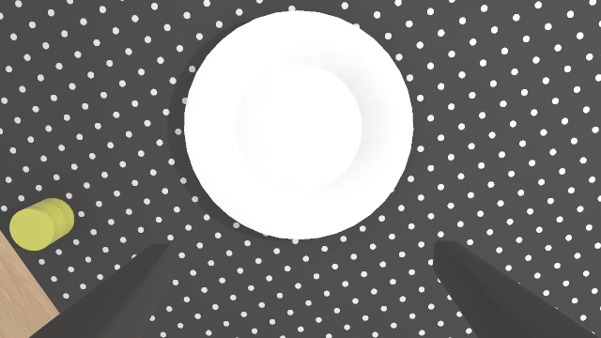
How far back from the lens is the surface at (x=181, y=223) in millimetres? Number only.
420
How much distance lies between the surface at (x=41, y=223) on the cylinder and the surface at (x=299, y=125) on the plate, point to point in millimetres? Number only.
230
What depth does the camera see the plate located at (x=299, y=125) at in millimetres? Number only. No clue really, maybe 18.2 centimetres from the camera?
396
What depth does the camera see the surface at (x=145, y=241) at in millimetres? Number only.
424
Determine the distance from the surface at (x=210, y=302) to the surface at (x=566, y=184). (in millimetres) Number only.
338
